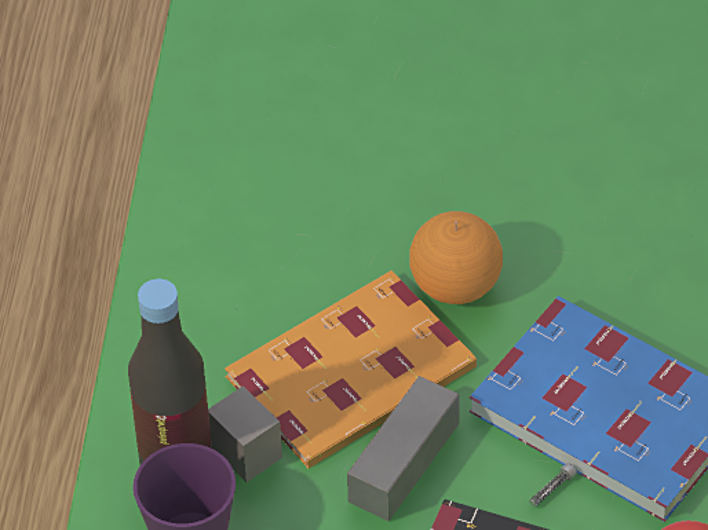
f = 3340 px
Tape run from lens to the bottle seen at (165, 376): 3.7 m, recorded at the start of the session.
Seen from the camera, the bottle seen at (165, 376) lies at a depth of 3.7 m.
